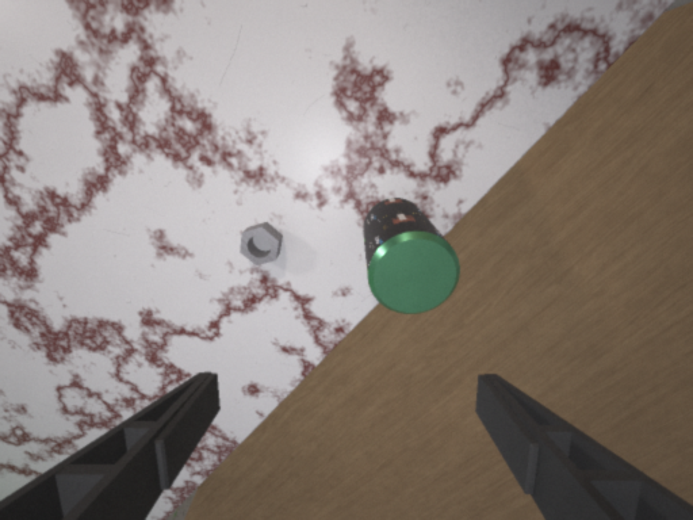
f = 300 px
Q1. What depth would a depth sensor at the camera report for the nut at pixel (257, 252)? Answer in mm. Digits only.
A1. 332

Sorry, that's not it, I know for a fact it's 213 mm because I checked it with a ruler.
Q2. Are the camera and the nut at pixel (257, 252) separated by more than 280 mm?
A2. Nope

